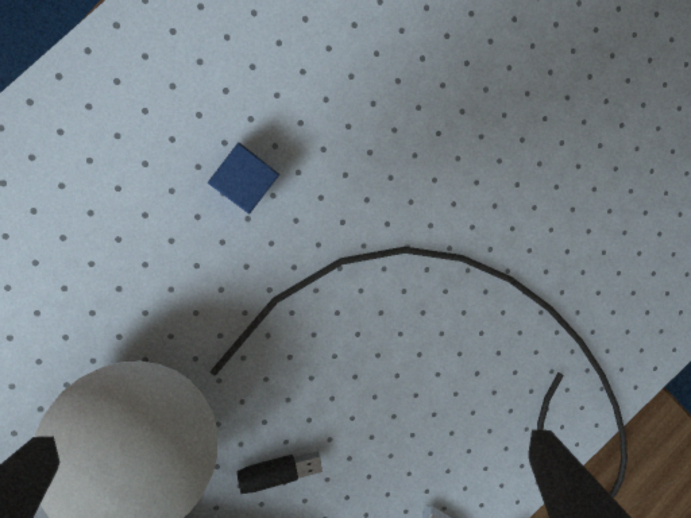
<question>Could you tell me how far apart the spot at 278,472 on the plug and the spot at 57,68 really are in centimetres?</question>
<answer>19</answer>
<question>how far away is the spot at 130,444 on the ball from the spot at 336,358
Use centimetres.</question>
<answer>10</answer>
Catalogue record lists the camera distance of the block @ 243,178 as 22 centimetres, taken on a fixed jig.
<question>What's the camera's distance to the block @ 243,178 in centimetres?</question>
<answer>22</answer>
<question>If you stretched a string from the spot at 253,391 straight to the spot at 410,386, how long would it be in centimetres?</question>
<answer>8</answer>
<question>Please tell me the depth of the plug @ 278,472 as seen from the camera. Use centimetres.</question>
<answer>26</answer>
